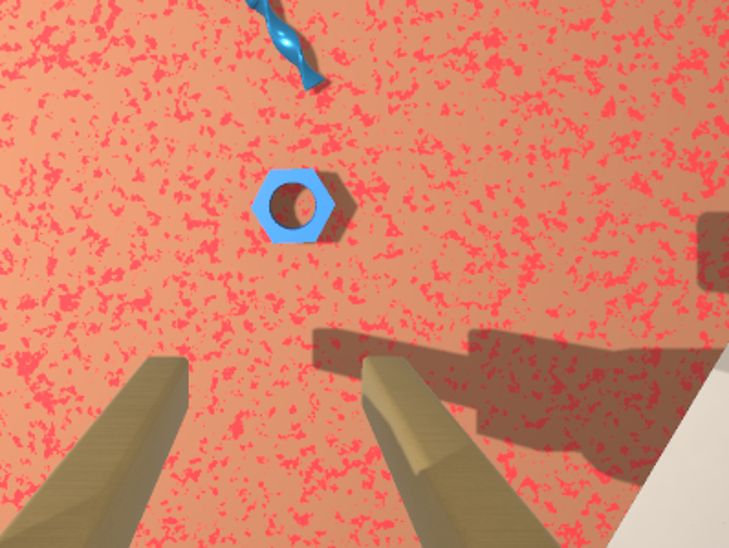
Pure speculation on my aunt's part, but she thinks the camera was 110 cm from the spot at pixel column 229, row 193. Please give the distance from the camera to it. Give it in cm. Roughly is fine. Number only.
21
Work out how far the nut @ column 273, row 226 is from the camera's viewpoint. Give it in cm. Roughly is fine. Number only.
20
